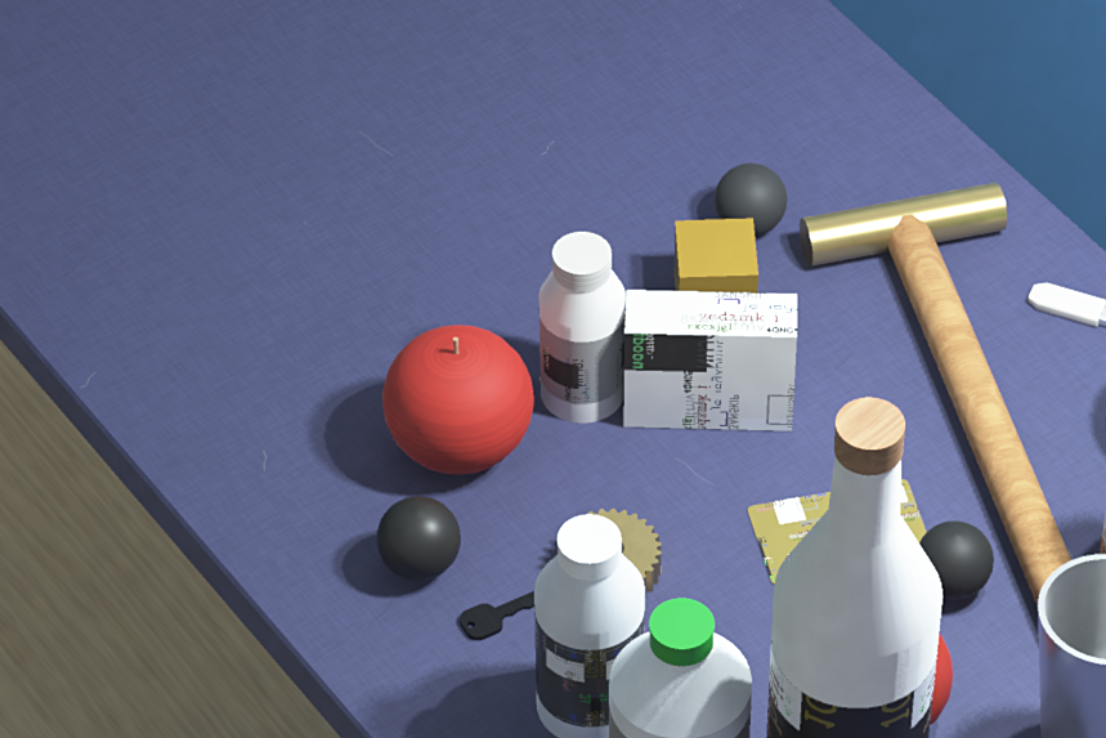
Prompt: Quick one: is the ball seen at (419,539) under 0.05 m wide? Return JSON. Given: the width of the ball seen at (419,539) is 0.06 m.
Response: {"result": false}

